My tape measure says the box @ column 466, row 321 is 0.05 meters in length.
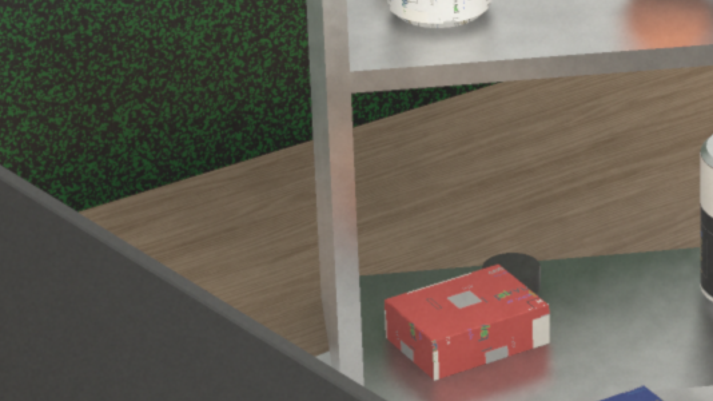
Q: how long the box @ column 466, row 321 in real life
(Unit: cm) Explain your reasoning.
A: Physical size ≈ 5.0 cm (given)
There's nothing to calculate: the length is 5.0 cm.
